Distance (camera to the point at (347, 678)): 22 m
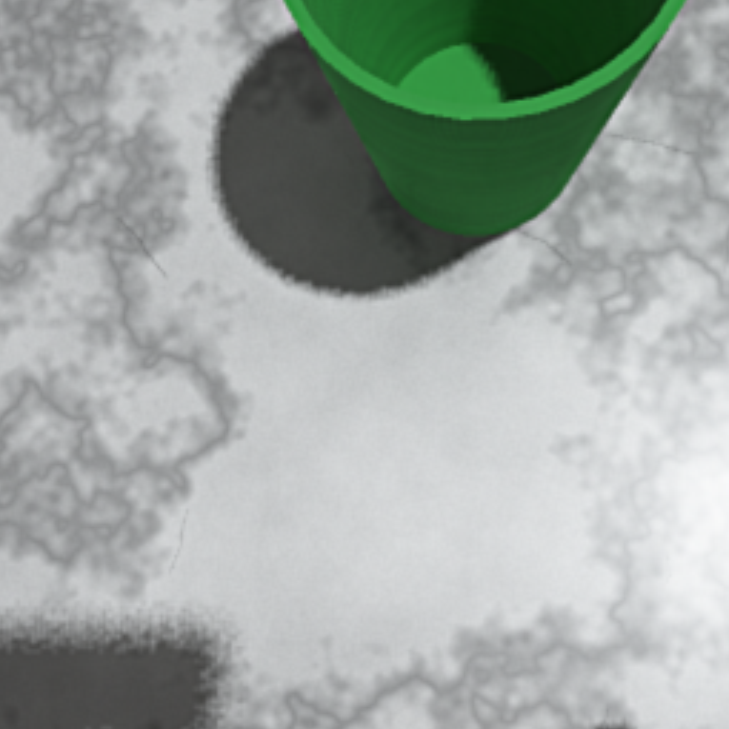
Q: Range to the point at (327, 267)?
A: 25cm
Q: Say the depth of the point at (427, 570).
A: 22cm
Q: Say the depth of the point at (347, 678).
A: 22 m can't be right. It looks like about 22cm.
